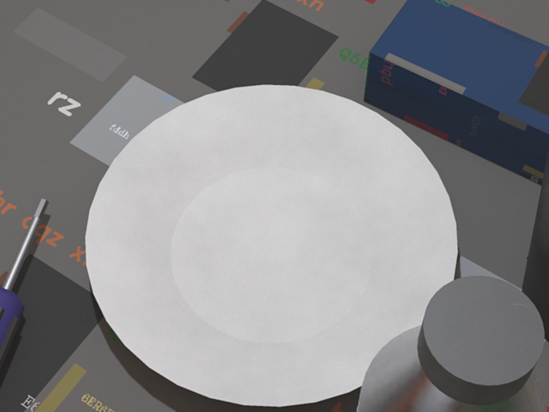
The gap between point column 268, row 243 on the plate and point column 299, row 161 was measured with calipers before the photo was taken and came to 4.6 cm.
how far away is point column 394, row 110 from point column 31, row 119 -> 17.7 cm
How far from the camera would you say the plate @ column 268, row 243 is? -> 47.1 cm
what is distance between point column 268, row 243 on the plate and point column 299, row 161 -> 4.6 cm
